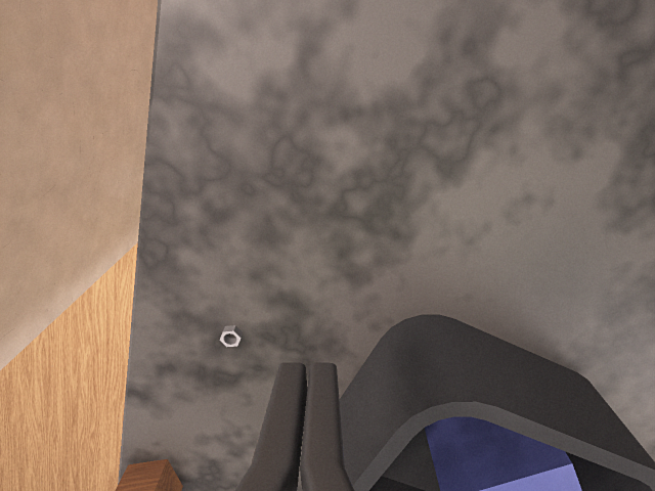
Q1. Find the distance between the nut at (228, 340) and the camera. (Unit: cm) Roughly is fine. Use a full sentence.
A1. The camera is separated from the nut at (228, 340) by 21 centimeters.

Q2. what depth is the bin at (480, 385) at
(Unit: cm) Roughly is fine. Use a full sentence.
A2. Measured from the camera, the bin at (480, 385) is 16 centimeters away.

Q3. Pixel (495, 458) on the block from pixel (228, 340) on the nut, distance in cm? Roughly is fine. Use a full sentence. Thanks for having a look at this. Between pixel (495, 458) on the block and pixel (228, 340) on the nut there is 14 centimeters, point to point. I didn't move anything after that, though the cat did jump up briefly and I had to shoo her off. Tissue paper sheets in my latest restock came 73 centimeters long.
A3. Measured in 3D, the distance from pixel (495, 458) on the block to pixel (228, 340) on the nut is 14 centimeters.

